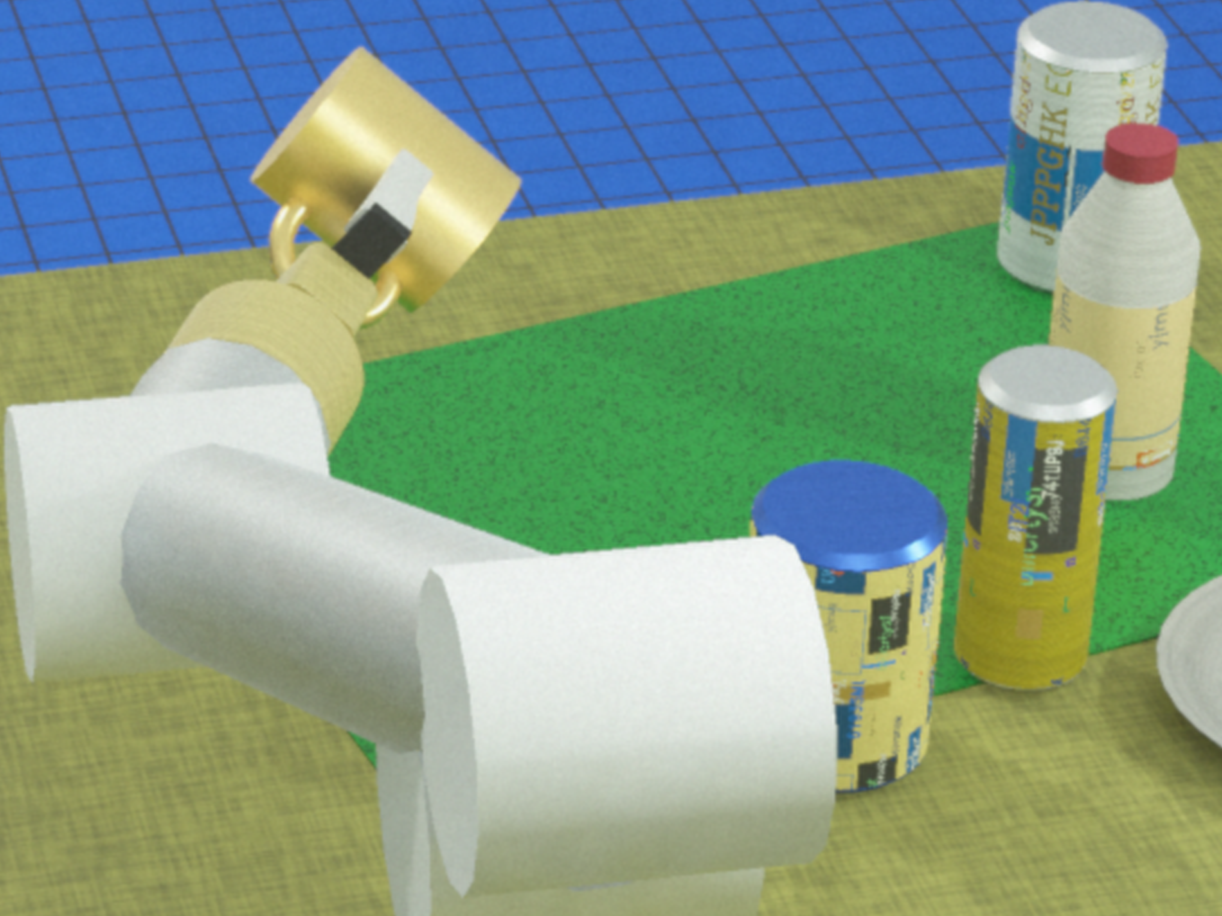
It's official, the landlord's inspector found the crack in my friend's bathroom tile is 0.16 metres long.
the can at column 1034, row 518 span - 0.14 metres.
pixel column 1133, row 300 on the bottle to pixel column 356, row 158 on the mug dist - 0.34 metres.
